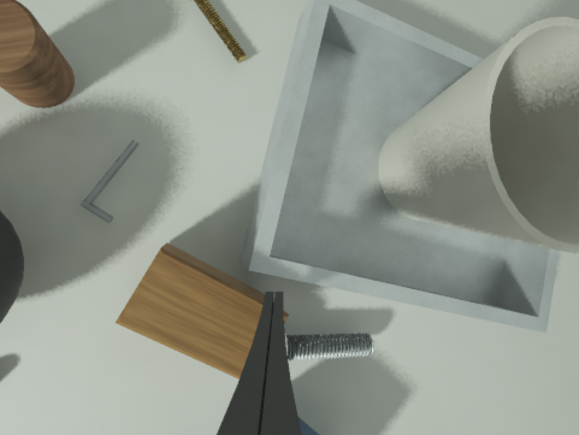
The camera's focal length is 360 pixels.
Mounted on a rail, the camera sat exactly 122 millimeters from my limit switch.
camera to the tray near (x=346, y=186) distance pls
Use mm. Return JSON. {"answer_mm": 193}
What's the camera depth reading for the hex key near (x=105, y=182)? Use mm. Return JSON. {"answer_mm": 161}
